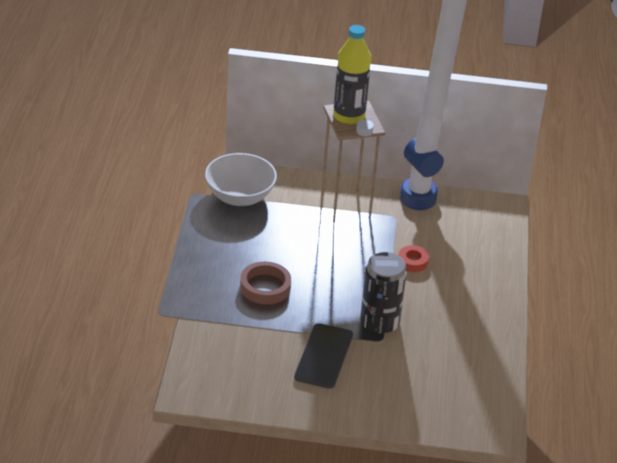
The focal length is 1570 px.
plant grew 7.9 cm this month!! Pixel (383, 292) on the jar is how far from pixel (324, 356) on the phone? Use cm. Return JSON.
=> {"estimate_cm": 16}
